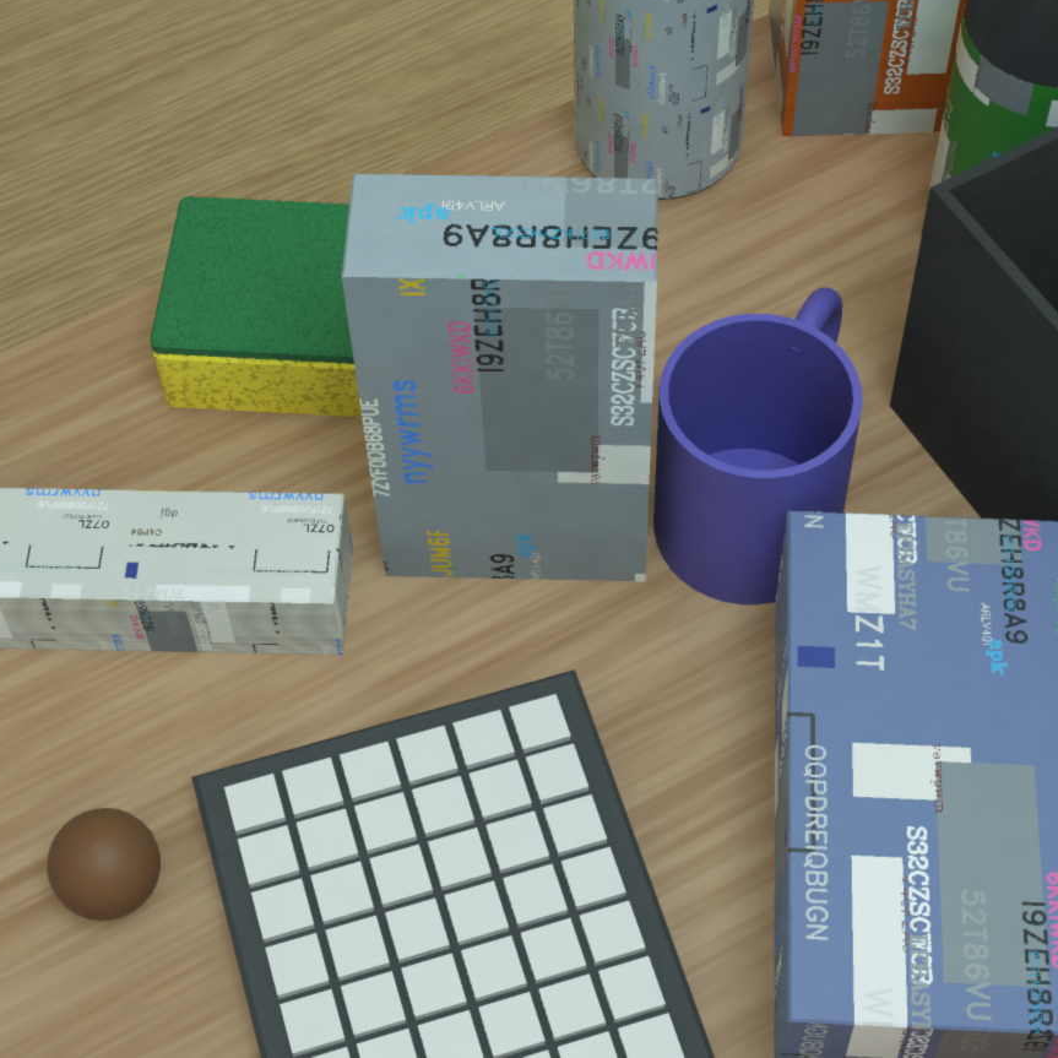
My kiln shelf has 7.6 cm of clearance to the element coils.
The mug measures 6 cm across.
